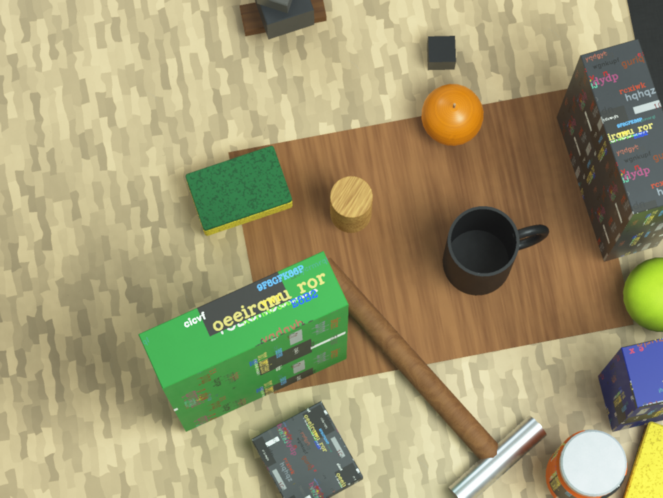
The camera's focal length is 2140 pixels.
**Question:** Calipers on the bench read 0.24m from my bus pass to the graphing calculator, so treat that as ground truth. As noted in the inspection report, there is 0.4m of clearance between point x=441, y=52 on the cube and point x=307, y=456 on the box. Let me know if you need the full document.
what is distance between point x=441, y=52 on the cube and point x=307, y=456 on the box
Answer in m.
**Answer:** 0.4m

